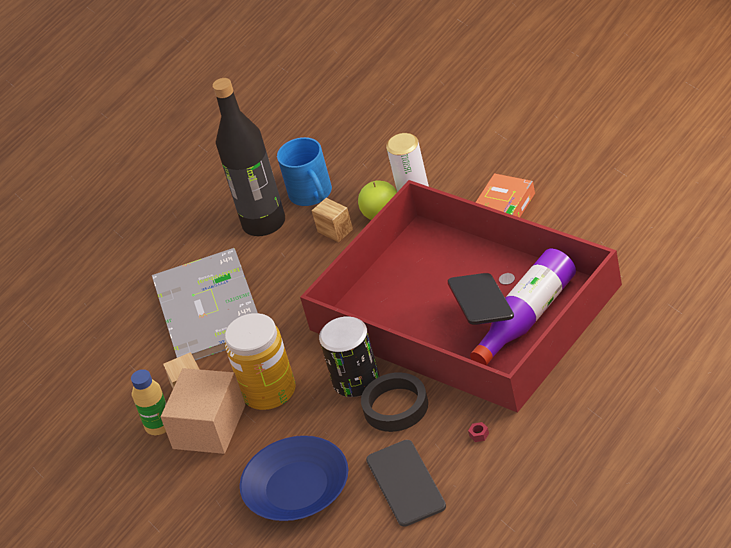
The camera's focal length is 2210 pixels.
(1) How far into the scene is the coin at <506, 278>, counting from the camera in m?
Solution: 3.51 metres
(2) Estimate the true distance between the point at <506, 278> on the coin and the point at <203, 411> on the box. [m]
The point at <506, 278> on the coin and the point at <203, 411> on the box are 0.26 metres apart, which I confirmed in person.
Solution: 0.26 metres
